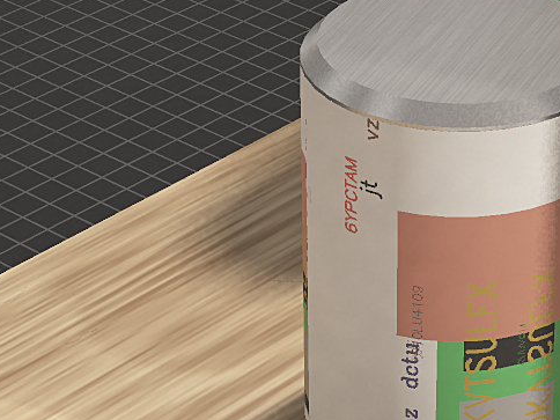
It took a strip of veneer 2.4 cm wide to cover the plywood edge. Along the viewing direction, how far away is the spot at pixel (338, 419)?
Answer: The spot at pixel (338, 419) has a depth from the camera of 61.2 cm.
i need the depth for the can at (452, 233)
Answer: The distance between the lens and the can at (452, 233) is 56.9 cm.
